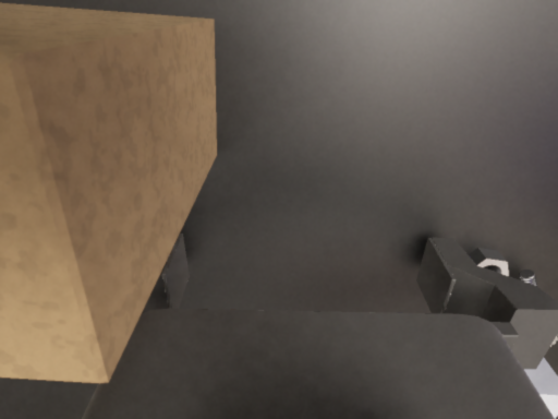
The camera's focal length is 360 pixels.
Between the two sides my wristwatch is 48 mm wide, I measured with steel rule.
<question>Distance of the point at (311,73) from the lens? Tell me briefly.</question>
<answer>The distance between the lens and the point at (311,73) is 126 mm.</answer>
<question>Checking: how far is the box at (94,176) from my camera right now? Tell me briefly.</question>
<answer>The box at (94,176) sits 47 mm from the camera.</answer>
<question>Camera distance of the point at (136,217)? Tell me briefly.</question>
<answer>Relative to the camera, the point at (136,217) sits at a depth of 63 mm.</answer>
